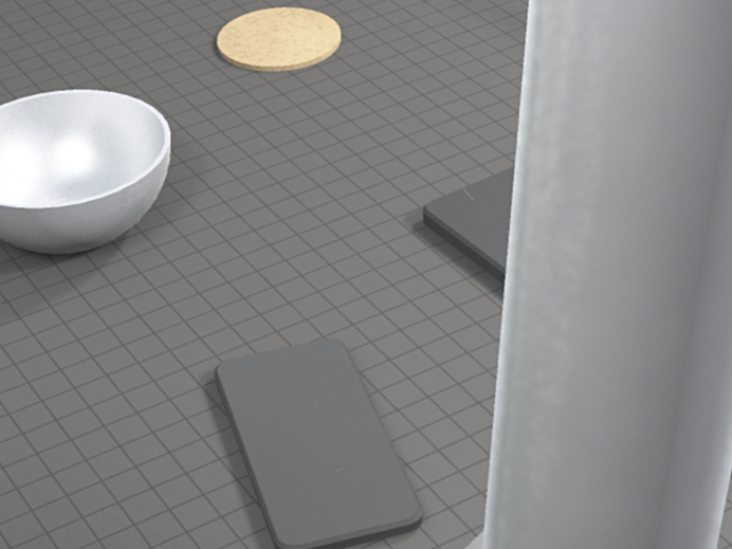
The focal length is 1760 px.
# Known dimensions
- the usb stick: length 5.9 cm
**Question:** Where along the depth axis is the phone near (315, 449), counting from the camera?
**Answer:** The phone near (315, 449) sits about 87.4 cm away.

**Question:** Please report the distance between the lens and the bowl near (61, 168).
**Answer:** Close to 109 cm.

